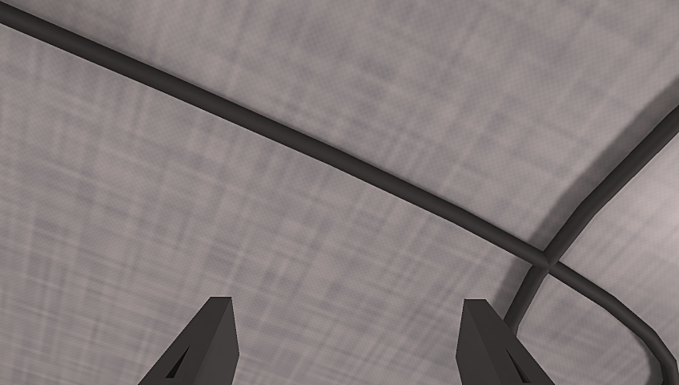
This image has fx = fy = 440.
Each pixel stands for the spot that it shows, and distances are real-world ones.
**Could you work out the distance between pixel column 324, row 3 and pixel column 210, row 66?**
35 millimeters.

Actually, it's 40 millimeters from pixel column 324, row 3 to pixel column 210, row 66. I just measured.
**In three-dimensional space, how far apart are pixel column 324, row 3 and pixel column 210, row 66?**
40 millimeters.

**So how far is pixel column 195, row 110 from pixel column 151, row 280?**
76 millimeters.

